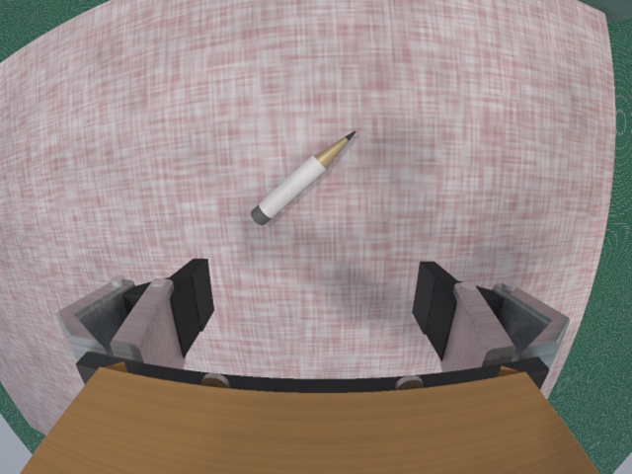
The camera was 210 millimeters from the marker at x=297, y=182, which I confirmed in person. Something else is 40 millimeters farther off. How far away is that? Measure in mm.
250 millimeters

